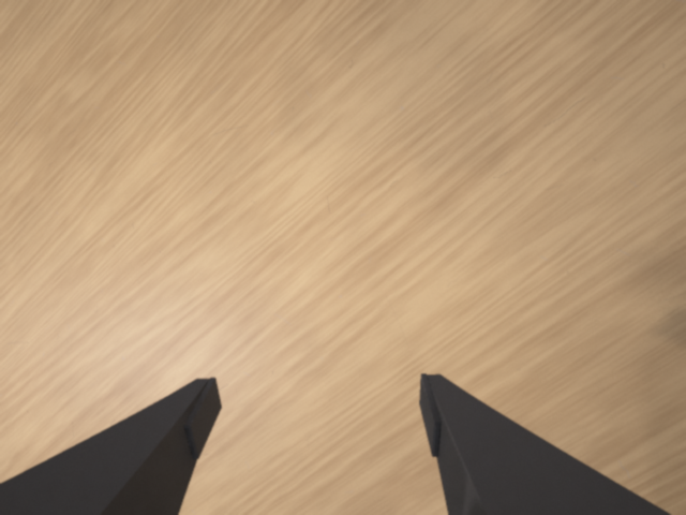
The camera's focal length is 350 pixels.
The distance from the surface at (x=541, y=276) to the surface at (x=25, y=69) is 45.3 cm.
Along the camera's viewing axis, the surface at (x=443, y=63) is 19.2 cm out.
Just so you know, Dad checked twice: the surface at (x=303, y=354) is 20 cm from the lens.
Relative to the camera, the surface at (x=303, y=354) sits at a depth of 20 cm.
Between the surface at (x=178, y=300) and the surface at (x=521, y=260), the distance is 20.8 cm.
